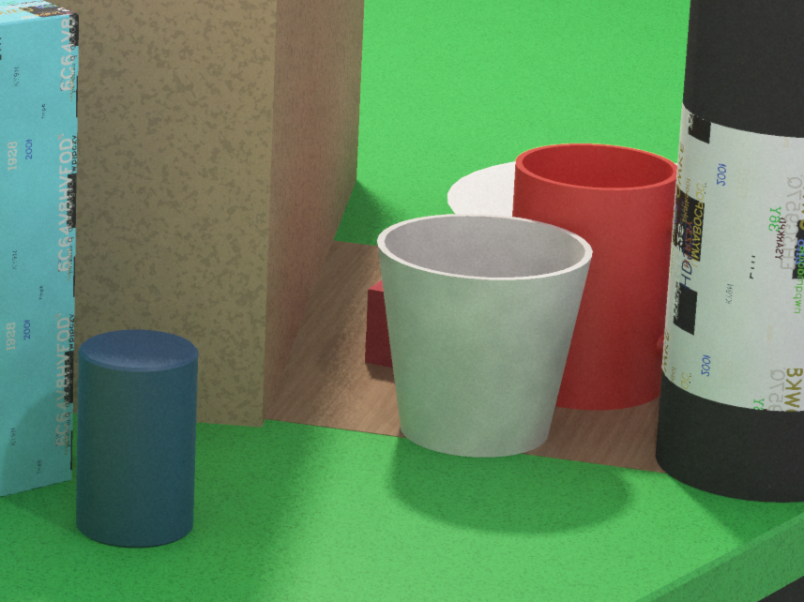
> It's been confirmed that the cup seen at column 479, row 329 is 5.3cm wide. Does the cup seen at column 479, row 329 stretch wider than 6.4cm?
no
